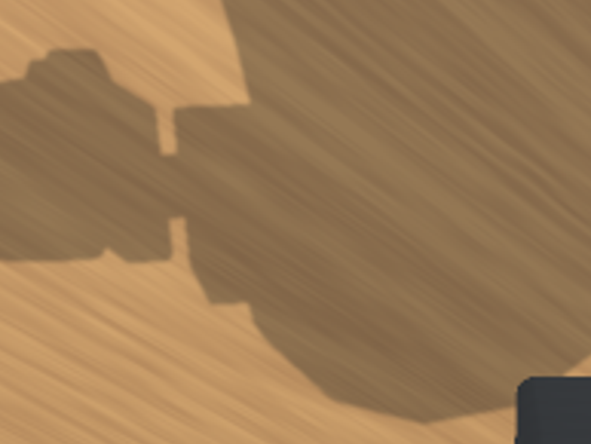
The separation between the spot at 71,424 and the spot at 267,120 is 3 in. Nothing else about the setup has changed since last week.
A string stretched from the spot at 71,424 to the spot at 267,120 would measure 3 in.
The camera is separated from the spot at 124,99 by 10 in.
